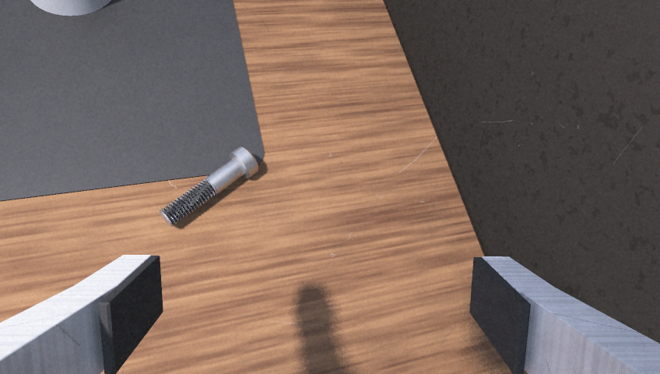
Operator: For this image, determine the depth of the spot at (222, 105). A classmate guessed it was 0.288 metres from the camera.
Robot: Approximately 0.299 metres
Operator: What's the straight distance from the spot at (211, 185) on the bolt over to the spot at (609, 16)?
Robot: Approximately 0.266 metres
